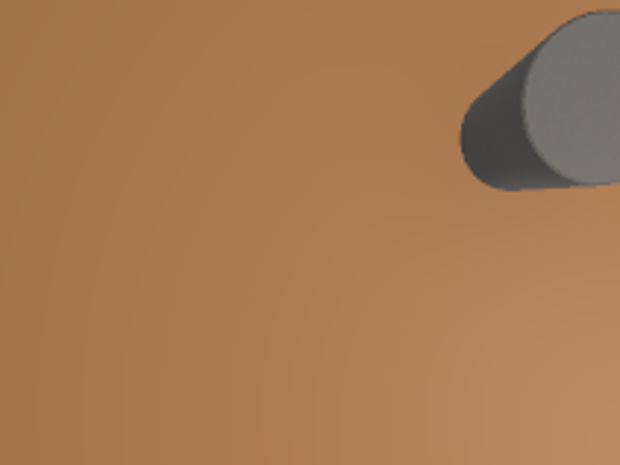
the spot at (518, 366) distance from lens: 7 inches
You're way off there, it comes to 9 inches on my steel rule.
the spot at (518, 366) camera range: 9 inches
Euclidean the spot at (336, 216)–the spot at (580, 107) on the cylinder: 4.1 inches
